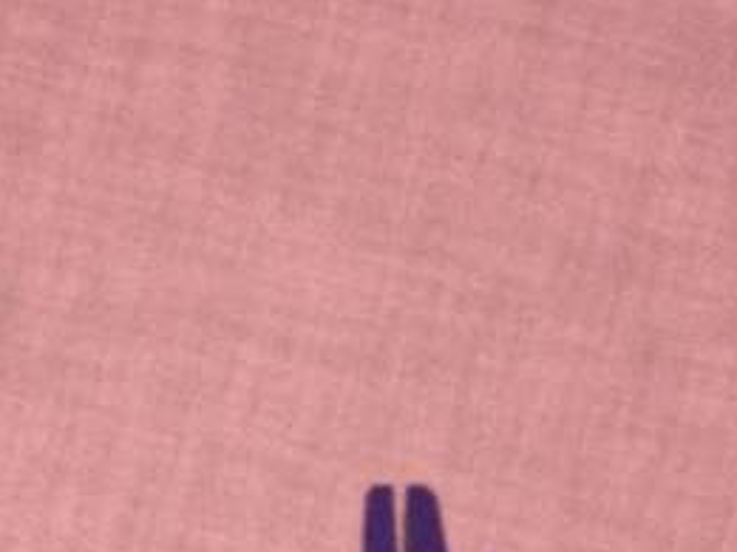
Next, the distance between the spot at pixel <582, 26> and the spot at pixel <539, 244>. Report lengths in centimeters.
4.3 cm
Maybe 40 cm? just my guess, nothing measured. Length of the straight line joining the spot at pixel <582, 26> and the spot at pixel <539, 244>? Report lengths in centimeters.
4.3 cm
